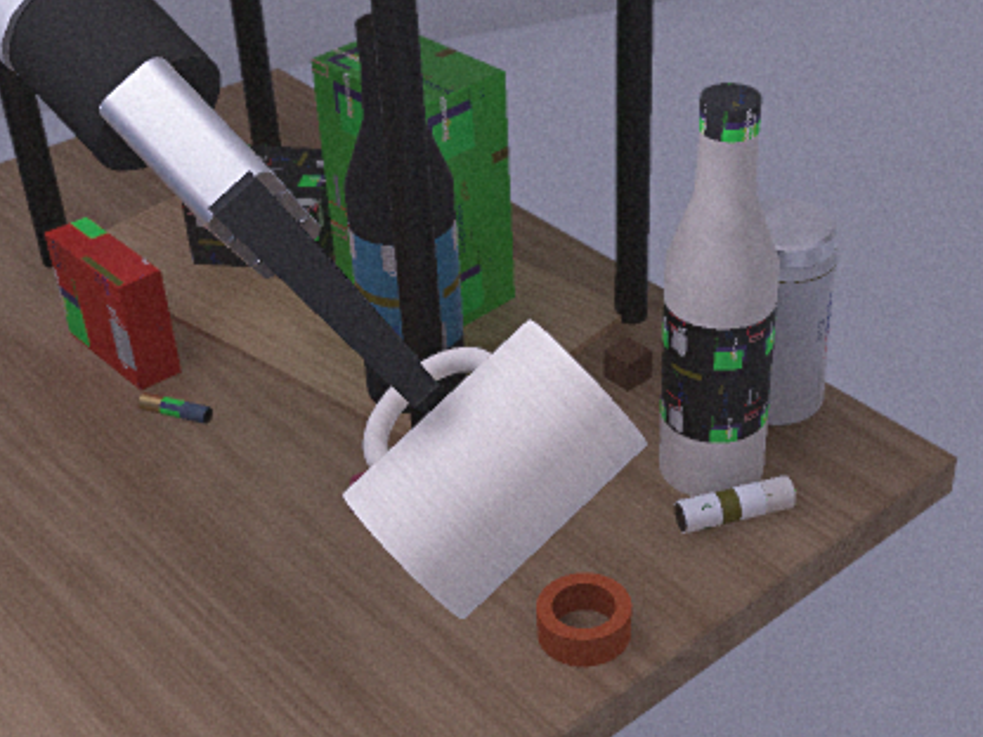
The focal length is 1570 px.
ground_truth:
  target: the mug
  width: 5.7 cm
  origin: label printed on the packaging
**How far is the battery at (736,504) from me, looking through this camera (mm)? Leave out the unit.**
764

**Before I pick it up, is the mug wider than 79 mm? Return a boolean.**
False

